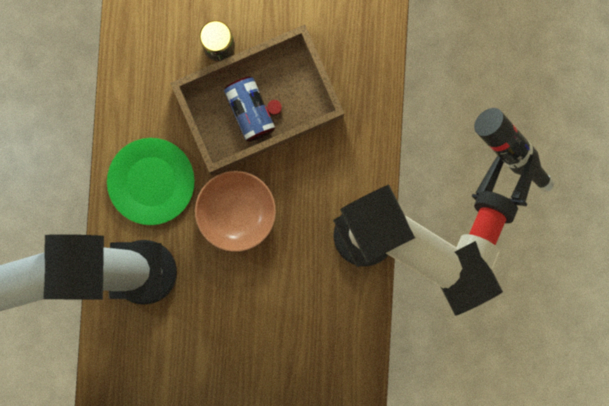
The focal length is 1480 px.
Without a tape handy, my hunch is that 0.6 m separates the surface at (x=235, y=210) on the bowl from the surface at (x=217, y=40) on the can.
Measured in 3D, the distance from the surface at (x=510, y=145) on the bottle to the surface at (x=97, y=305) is 0.9 m.
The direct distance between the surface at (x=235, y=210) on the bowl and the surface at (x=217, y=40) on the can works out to 0.4 m.
